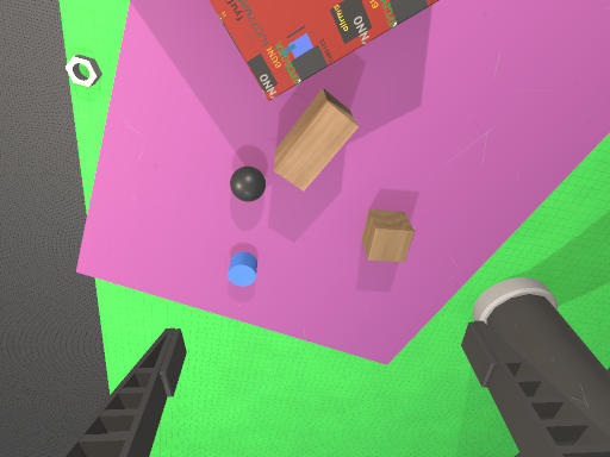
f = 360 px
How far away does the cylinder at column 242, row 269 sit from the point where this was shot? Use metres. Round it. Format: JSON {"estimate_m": 0.36}
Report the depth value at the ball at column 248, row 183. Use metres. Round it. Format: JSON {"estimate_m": 0.3}
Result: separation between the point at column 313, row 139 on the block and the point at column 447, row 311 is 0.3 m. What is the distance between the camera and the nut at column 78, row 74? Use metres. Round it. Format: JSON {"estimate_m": 0.28}
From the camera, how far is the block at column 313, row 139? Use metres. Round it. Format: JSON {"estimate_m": 0.27}
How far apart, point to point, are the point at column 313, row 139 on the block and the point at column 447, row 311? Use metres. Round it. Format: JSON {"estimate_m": 0.3}
